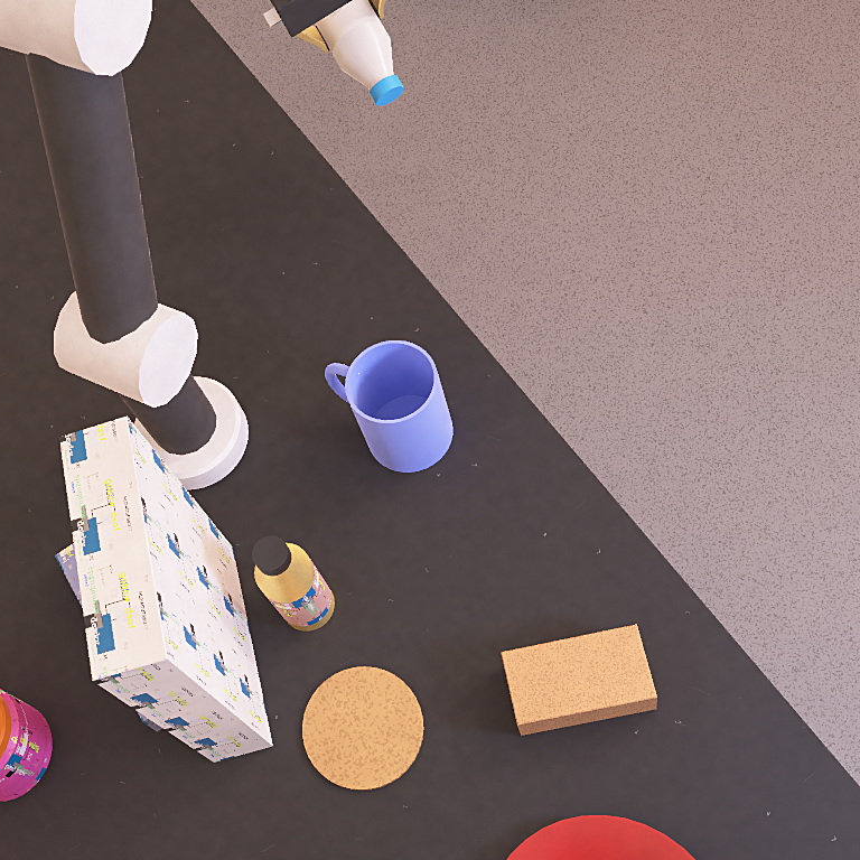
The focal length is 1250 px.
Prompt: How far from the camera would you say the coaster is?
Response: ~41.9 inches

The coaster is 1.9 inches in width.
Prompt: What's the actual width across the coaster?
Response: 1.9 inches

